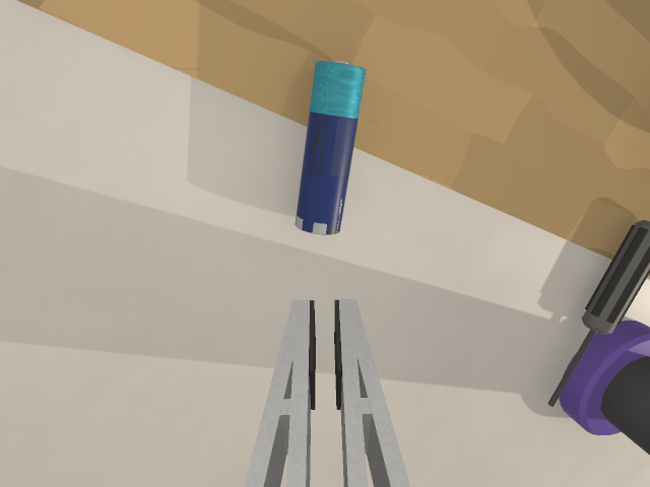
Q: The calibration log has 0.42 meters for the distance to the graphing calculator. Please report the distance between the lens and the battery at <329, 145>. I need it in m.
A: Approx. 0.172 meters.
